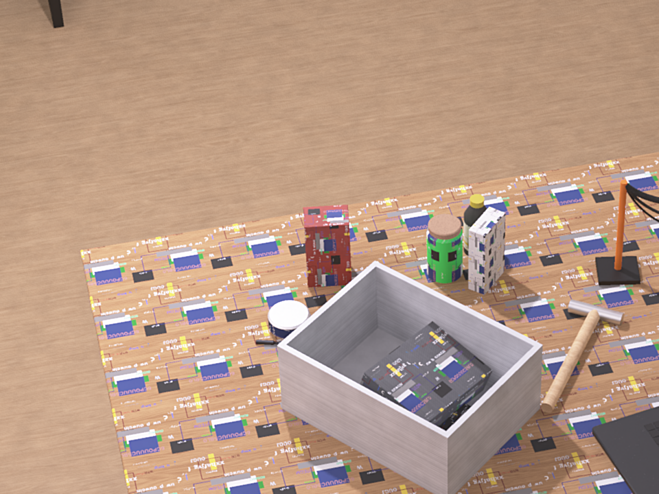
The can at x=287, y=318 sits 4.25 meters from the camera.
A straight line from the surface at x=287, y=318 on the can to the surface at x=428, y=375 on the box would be 0.37 meters long.
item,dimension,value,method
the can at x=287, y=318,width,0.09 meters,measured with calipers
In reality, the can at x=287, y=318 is 0.09 meters wide.
